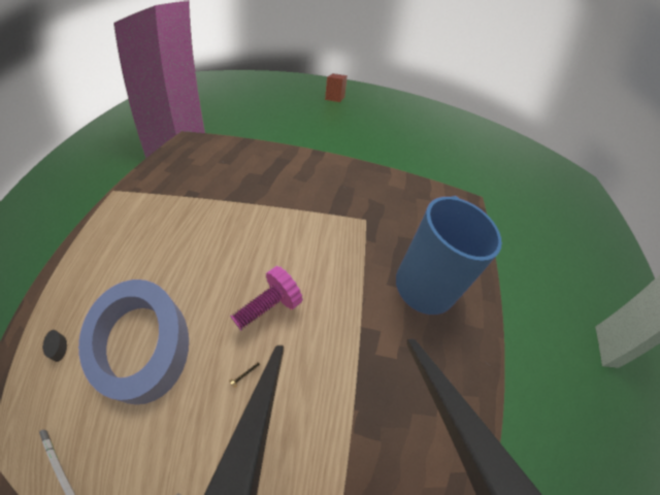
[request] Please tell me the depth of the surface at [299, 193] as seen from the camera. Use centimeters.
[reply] 33.1 cm
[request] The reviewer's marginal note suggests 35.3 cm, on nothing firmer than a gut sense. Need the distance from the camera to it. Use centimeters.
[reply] 33.1 cm
